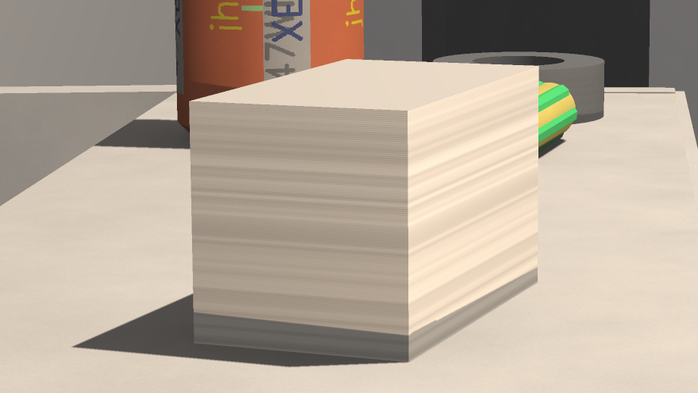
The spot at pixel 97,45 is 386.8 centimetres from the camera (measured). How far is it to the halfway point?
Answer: 193.4 centimetres
